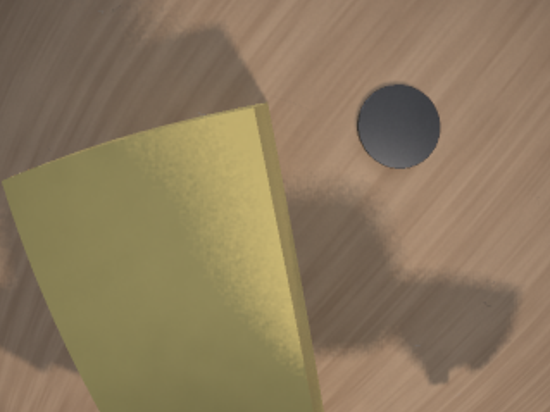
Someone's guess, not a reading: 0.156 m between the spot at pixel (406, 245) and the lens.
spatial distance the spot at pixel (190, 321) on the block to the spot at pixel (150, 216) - 0.019 m
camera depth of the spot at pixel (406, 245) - 0.113 m
